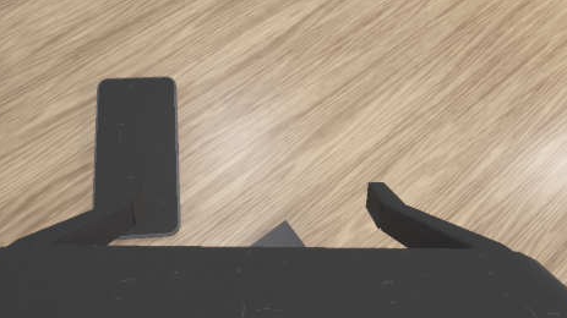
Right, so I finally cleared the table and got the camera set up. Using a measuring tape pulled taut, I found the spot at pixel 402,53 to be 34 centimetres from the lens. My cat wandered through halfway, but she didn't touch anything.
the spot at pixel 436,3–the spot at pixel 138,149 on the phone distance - 28 centimetres.
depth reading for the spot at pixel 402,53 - 34 centimetres.
